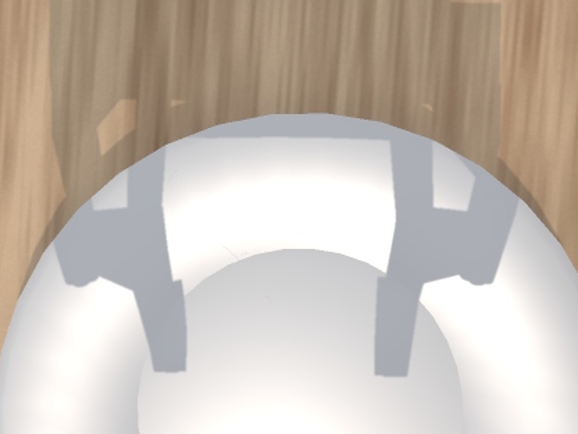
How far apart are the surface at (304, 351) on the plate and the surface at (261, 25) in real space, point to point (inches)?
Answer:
3.8
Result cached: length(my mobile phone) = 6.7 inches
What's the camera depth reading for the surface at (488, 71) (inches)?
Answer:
6.2
